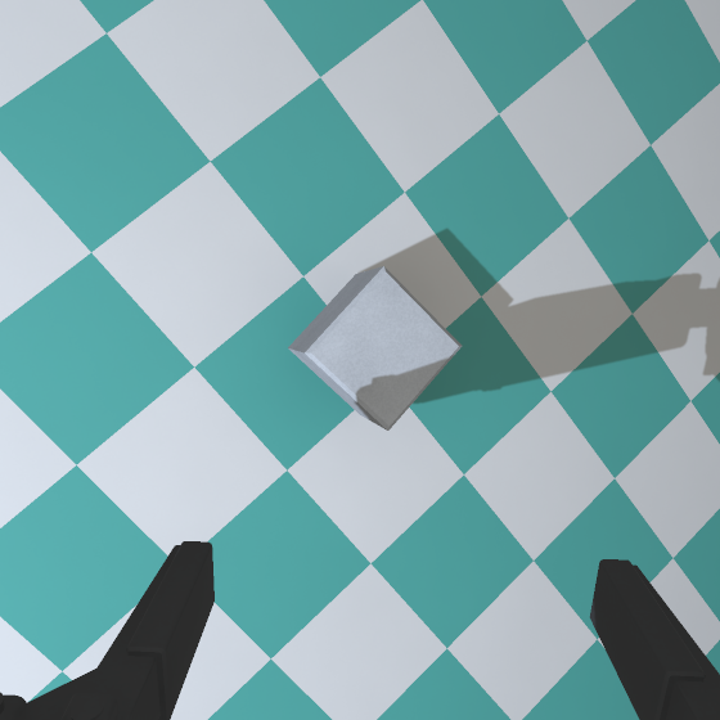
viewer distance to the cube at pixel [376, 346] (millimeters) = 190
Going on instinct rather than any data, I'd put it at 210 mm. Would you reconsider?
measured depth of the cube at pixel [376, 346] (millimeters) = 190
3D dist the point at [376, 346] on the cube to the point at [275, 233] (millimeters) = 61
